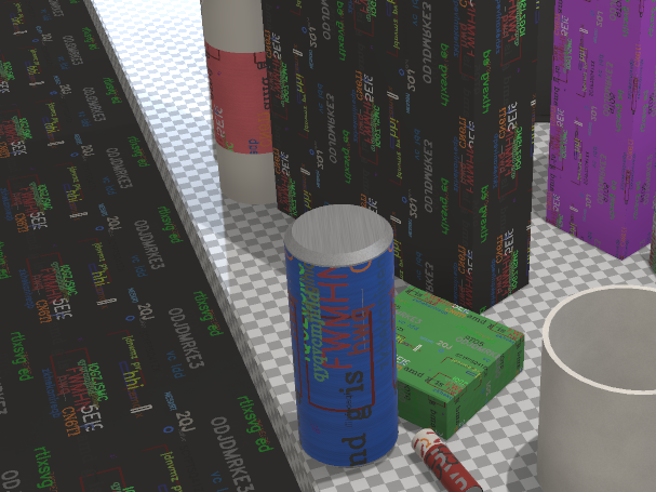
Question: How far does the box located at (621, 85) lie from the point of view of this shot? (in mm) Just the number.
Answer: 783

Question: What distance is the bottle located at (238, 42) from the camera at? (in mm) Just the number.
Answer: 859

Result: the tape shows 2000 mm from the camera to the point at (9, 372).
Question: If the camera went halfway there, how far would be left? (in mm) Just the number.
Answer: 1000

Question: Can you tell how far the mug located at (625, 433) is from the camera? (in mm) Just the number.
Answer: 618

